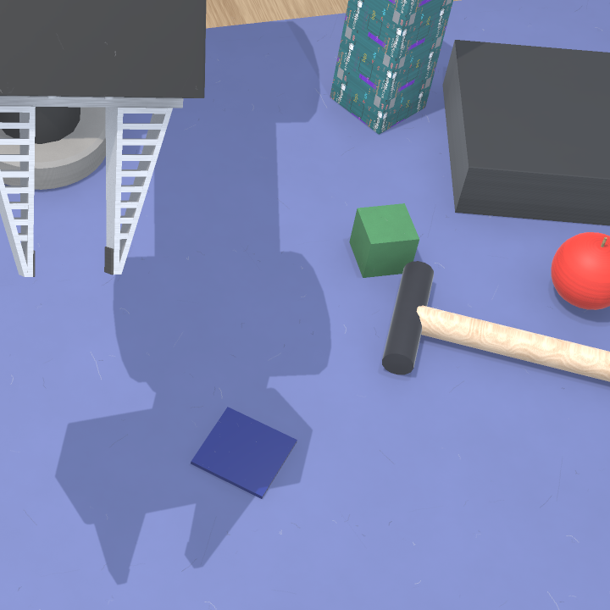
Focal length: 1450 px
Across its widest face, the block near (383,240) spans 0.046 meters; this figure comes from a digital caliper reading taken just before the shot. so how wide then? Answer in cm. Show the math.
Physical size ≈ 4.6 cm (given)
So the width is 4.6 cm.
